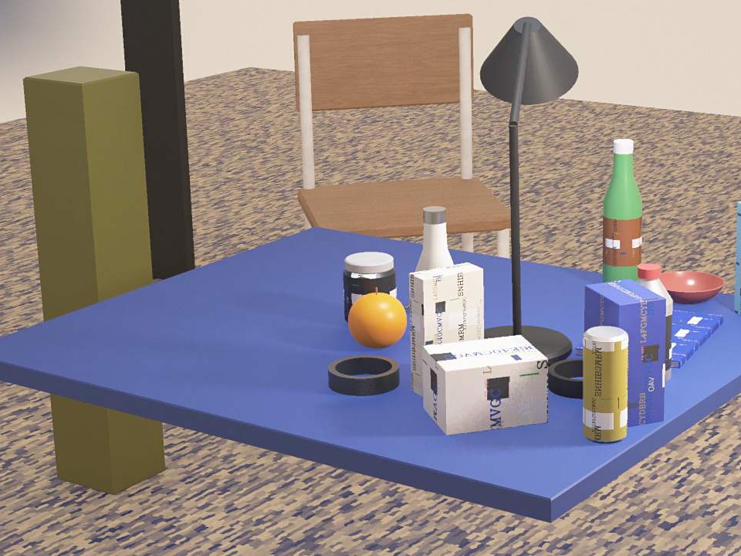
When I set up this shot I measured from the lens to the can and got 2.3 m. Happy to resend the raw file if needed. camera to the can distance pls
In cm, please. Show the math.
Distance from the camera ≈ 230.0 cm, as given
Answer: 230.0 cm
